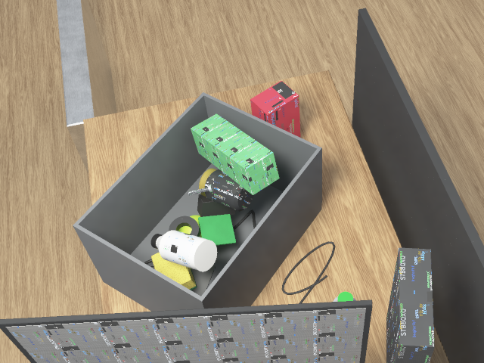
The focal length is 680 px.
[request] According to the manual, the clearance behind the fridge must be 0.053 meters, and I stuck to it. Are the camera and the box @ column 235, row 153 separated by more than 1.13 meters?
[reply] Yes.
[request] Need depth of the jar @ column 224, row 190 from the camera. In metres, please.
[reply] 1.37 meters.
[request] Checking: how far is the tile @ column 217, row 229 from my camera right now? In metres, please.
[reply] 1.43 meters.
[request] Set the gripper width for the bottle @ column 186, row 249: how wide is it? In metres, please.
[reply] 0.06 meters.
